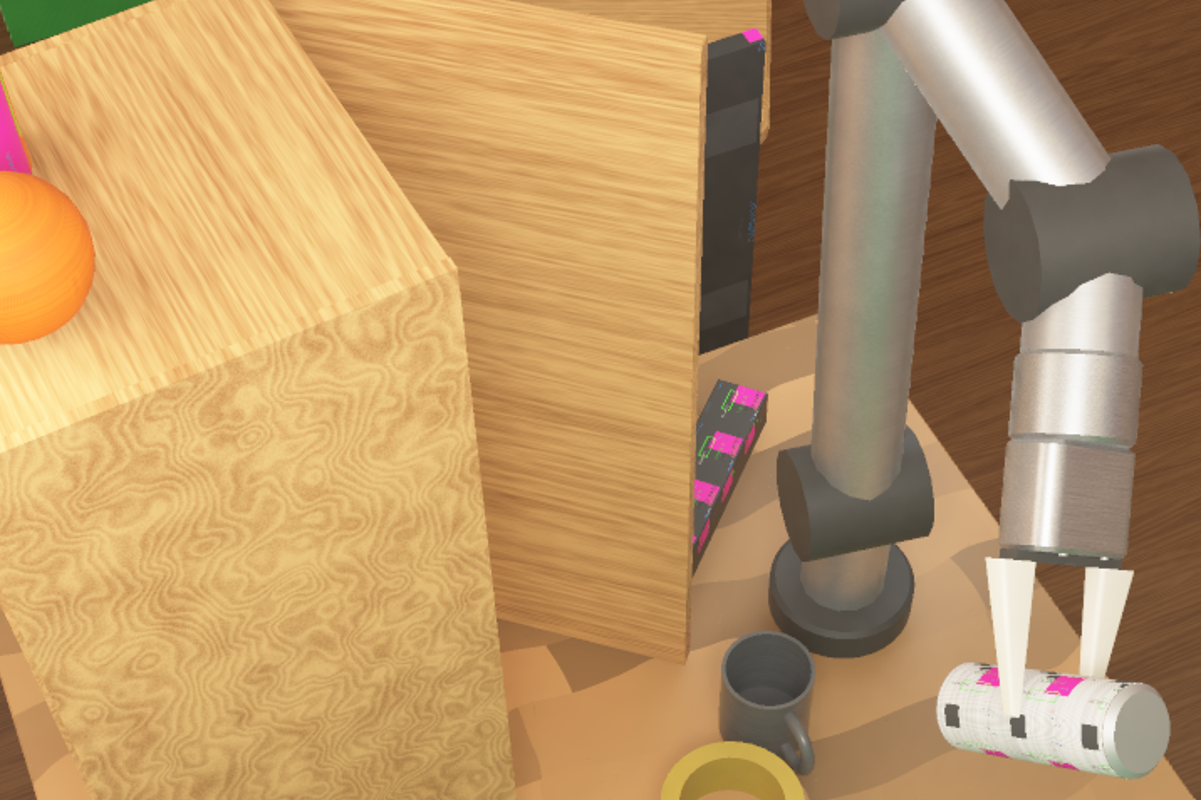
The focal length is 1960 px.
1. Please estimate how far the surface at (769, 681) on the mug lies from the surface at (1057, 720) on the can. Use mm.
432
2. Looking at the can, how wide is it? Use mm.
52
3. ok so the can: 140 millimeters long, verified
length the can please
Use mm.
140
